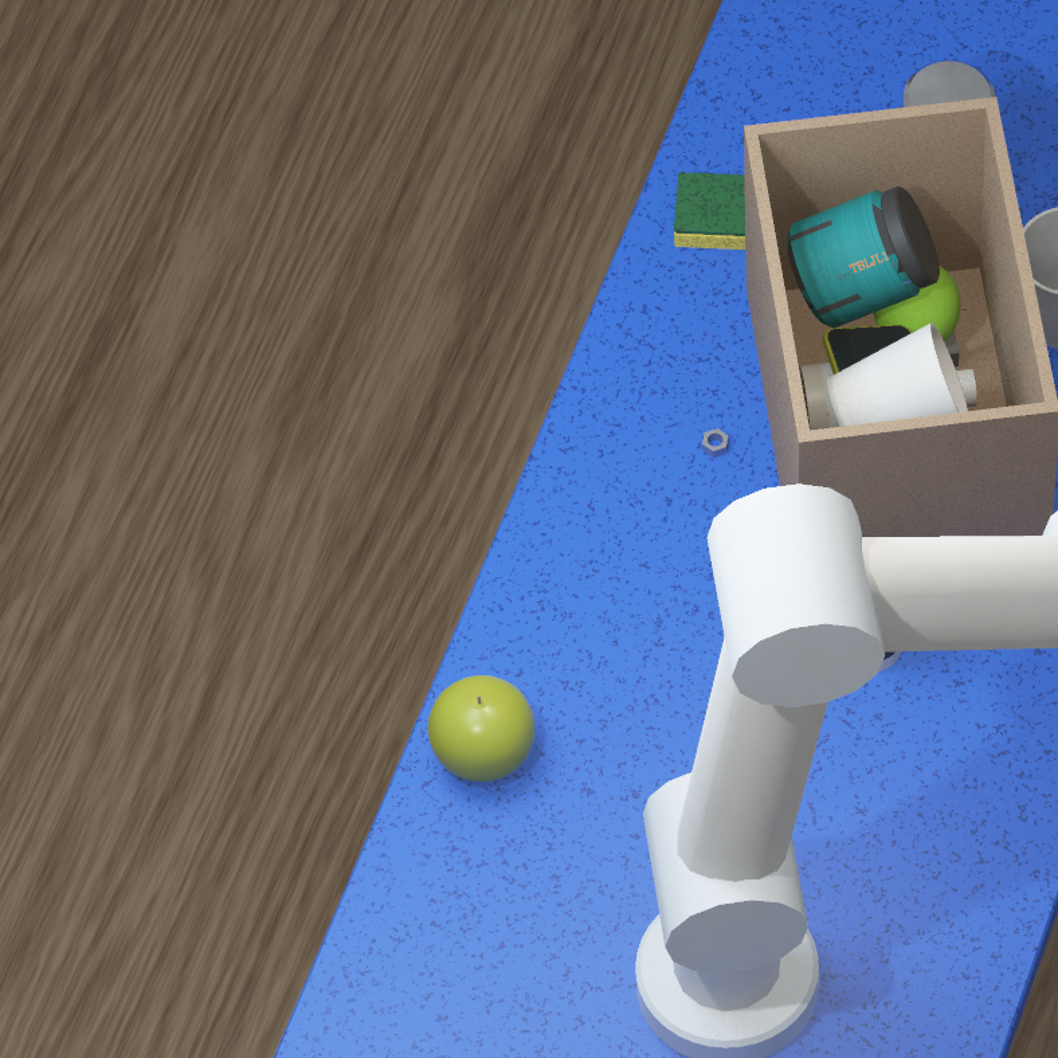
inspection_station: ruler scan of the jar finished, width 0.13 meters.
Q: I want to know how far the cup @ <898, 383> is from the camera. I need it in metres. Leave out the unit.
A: 5.56
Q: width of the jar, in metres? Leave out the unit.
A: 0.13
